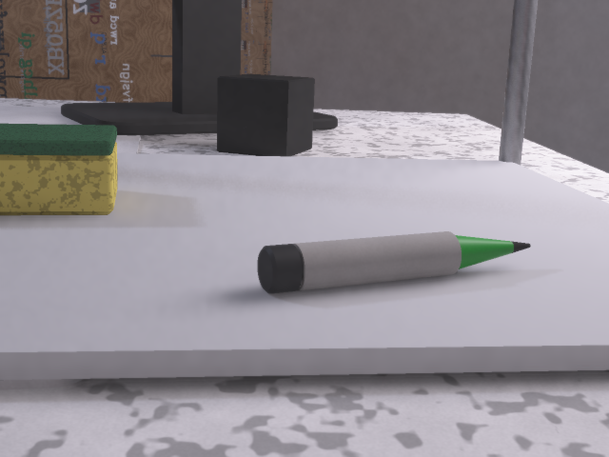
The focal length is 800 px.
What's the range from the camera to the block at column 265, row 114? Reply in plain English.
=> Somewhere near 554 mm.
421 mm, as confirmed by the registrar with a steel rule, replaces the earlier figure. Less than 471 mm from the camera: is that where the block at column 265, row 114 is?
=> yes
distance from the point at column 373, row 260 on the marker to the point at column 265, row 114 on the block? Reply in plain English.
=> 247 mm
